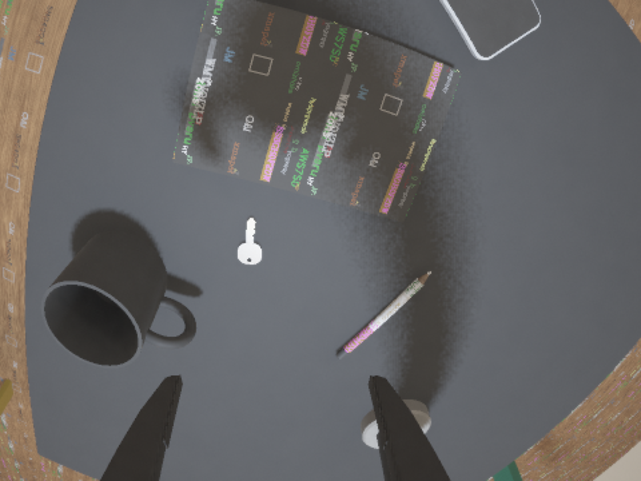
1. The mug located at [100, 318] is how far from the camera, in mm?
292 millimeters
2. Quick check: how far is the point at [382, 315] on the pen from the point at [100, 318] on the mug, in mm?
262 millimeters
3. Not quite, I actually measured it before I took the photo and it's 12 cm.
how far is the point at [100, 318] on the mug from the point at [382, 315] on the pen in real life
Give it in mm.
120 millimeters
